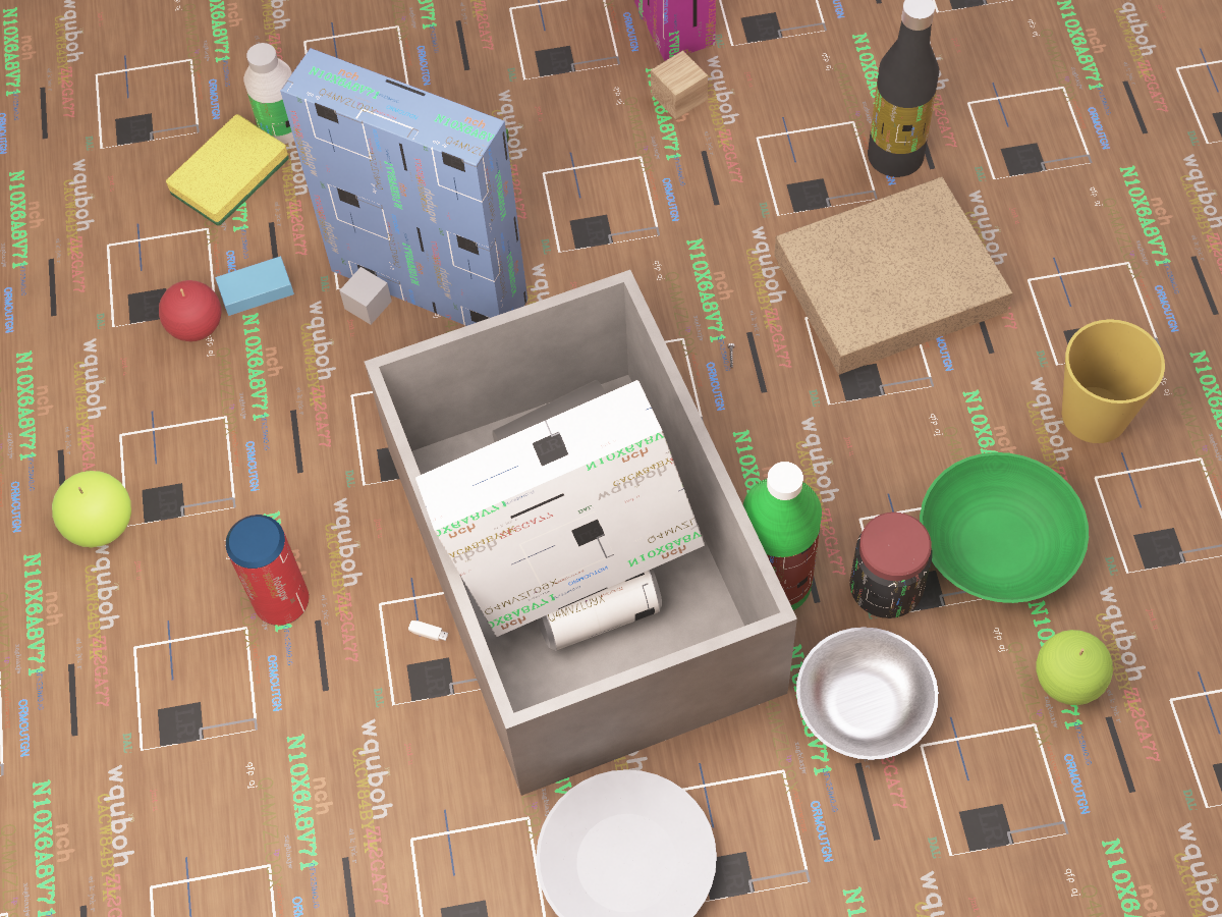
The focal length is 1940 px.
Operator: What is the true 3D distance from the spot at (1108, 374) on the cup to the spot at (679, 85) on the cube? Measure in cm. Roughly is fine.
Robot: It comes to 54 centimeters.
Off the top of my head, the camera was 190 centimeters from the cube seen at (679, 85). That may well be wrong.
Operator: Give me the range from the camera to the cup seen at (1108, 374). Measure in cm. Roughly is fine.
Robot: Estimated at 190 centimeters.
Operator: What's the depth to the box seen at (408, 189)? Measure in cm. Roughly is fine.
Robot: 180 centimeters, roughly.
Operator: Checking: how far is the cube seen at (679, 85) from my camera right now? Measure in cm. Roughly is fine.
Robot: It's roughly 206 centimeters from the lens.
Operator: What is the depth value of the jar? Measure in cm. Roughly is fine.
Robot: Estimated at 173 centimeters.
